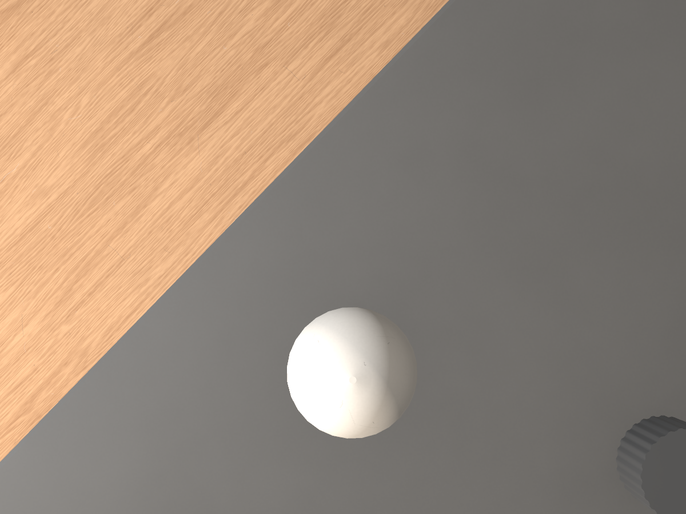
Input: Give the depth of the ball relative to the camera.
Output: ~24.1 cm.
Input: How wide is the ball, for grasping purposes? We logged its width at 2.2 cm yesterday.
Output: 2.2 cm.
